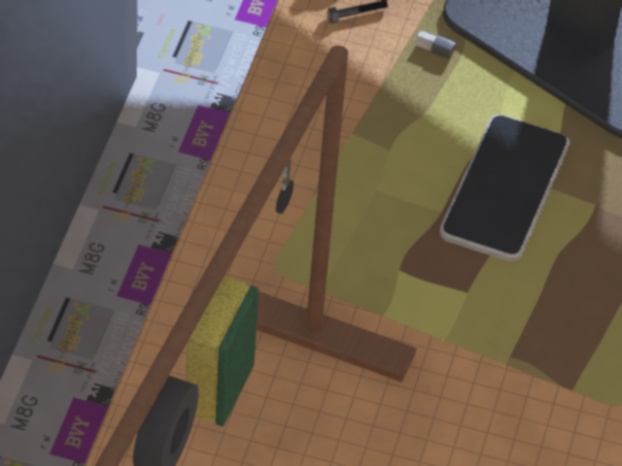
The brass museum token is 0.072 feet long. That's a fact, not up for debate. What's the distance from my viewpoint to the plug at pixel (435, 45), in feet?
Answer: Maybe 7.7 feet.
